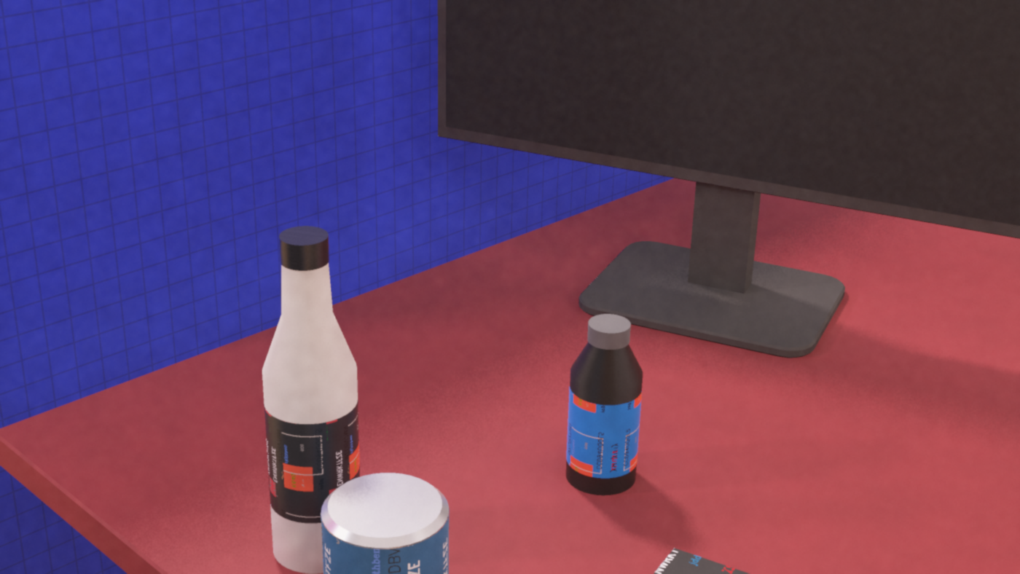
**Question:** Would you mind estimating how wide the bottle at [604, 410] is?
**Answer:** 0.051 m.

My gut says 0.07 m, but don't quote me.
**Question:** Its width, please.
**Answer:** 0.051 m.

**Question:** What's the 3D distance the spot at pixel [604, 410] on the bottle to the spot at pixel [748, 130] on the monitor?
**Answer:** 0.362 m.

